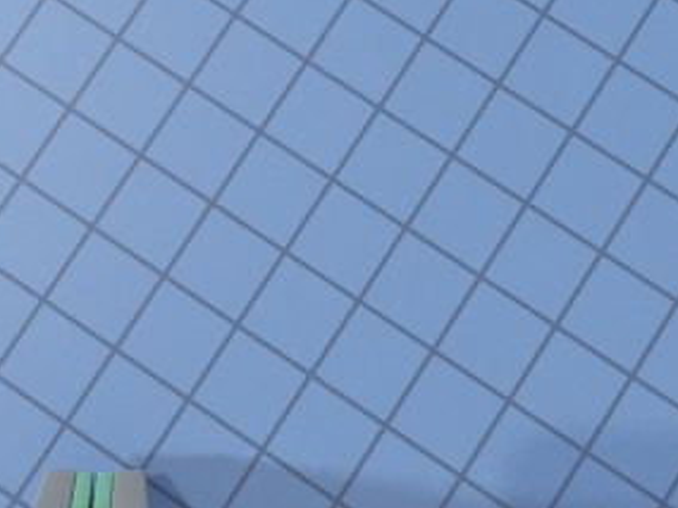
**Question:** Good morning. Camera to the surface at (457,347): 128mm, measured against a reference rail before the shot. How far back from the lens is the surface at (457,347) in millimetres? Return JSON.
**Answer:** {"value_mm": 128}

